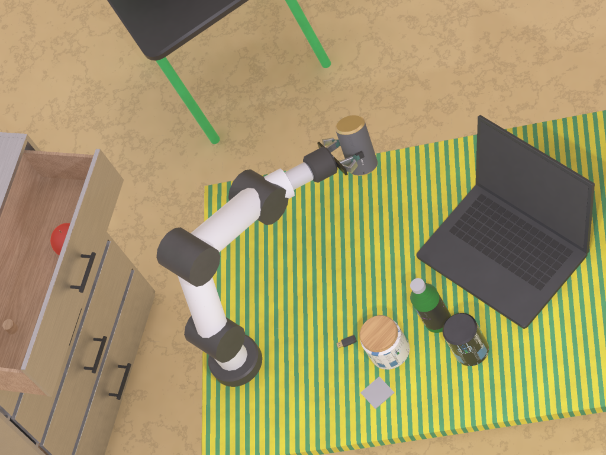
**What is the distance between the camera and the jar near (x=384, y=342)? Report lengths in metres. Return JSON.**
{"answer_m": 4.32}

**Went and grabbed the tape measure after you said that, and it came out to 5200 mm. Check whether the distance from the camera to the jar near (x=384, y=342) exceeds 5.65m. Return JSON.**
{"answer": false}

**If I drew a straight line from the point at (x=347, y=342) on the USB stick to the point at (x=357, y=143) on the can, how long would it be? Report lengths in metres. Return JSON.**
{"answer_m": 0.51}

